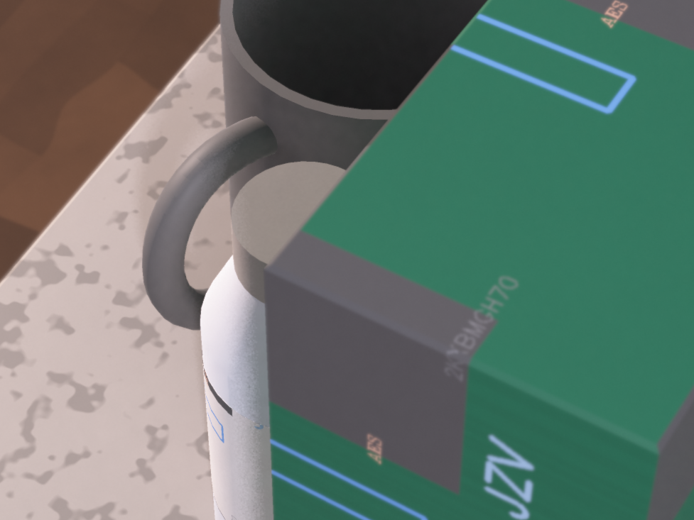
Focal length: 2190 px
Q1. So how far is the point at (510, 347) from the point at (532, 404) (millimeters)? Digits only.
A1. 8

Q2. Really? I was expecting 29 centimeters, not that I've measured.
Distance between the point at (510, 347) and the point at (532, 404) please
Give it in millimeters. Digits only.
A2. 8

